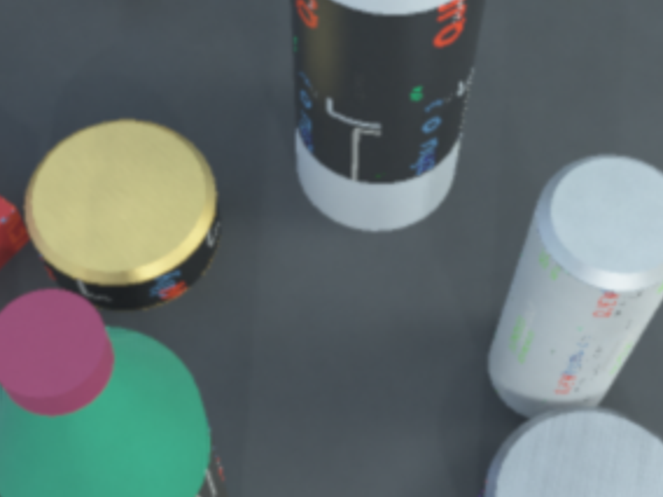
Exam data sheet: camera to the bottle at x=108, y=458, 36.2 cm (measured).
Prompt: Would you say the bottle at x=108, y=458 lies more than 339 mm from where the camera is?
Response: Yes

